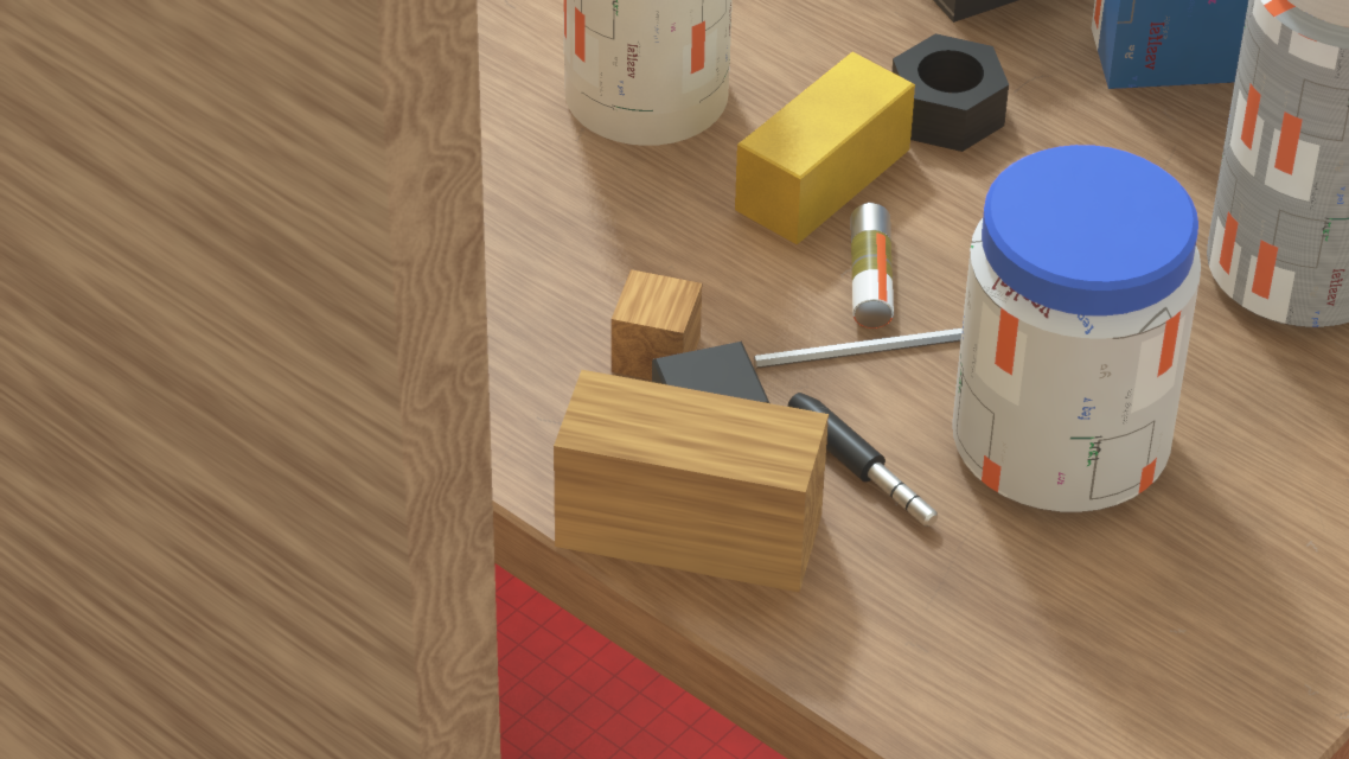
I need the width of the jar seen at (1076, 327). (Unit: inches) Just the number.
2.8
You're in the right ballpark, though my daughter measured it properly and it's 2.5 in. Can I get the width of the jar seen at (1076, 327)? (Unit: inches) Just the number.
2.5
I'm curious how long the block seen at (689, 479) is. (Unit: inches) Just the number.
3
